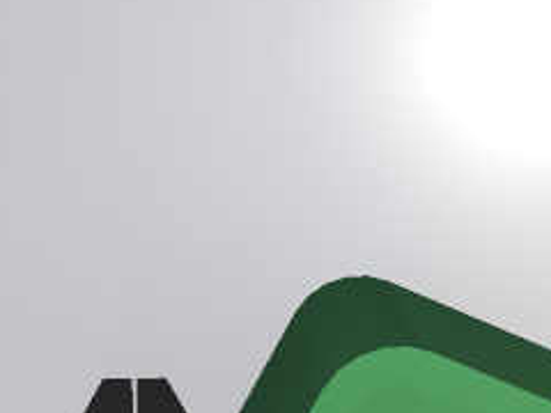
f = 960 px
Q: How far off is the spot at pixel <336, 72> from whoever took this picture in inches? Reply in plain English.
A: That's 7 inches.
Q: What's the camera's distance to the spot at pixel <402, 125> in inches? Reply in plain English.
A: 7 inches.
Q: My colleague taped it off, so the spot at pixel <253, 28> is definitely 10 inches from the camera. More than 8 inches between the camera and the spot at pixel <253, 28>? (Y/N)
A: Y.
